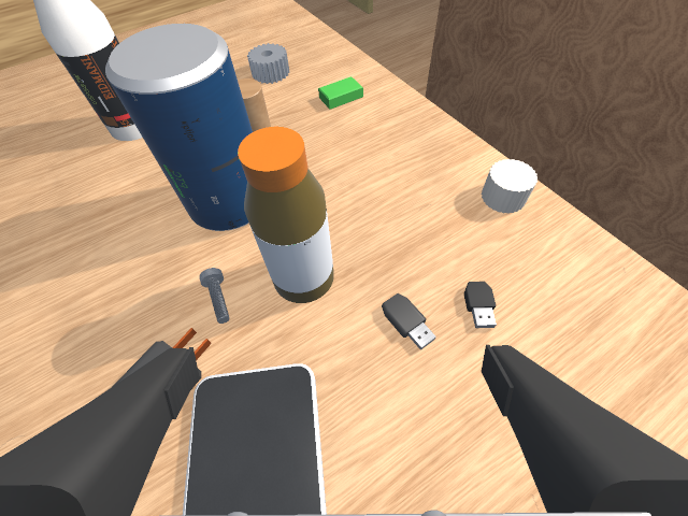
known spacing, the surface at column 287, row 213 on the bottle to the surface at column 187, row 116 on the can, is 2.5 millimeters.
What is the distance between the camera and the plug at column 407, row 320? Around 231 millimeters
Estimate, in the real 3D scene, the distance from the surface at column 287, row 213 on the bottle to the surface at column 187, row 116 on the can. Roughly 82 millimeters. The 2.5 millimeters figure must have the wrong number or unit.
